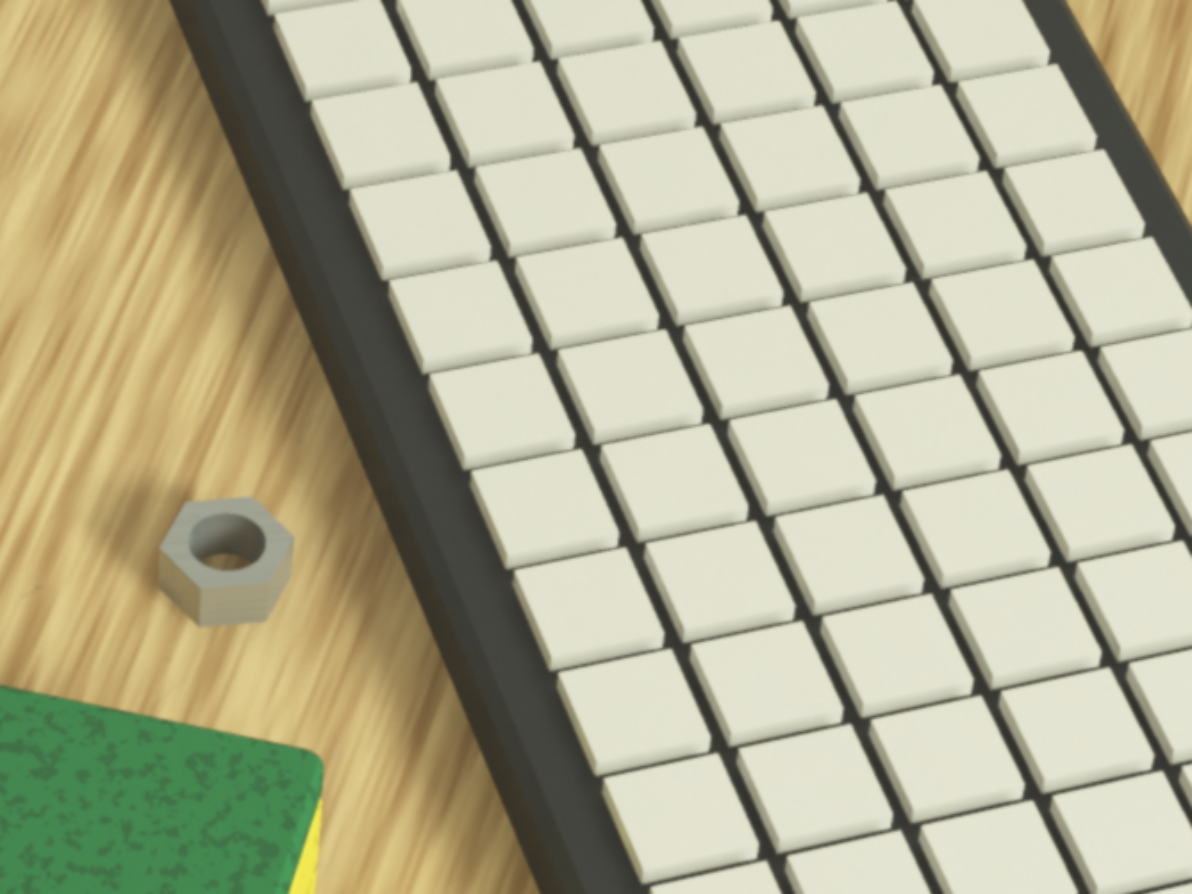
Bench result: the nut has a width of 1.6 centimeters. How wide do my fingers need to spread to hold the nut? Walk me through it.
True size = 1.6 cm, as given
So the width is 1.6 cm.
